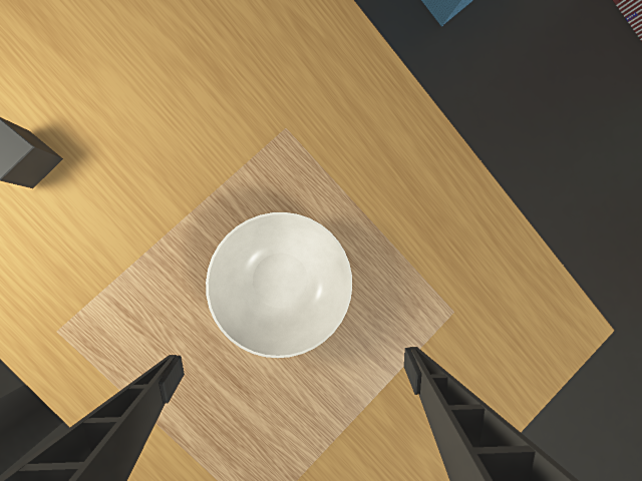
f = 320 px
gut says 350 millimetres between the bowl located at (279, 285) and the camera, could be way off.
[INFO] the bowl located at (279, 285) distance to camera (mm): 464
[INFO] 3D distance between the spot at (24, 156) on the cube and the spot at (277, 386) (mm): 426
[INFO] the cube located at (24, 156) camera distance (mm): 376
